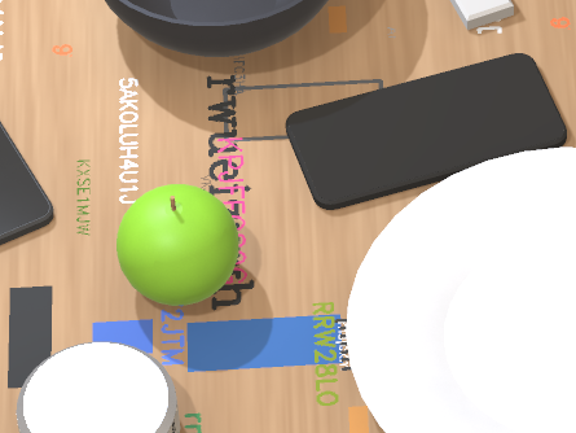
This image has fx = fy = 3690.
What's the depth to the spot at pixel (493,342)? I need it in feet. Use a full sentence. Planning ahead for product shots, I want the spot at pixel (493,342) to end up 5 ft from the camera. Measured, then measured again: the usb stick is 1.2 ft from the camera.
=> Measured from the camera, the spot at pixel (493,342) is 7 ft away.
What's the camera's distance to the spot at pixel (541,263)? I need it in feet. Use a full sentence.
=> The camera sees the spot at pixel (541,263) at a depth of 7 ft.
